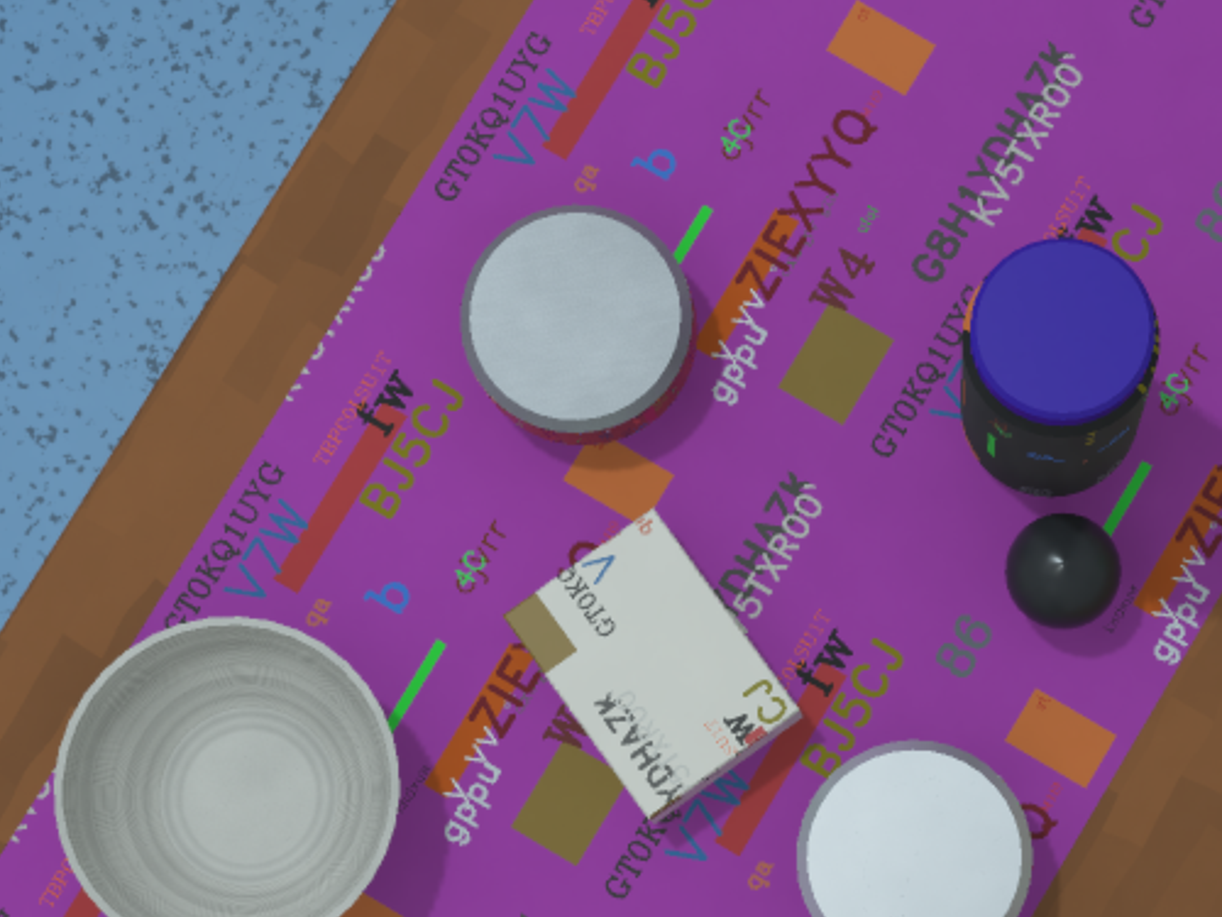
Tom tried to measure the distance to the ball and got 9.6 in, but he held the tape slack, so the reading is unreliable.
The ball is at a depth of 48.9 in.
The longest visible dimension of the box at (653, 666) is 3.7 in.
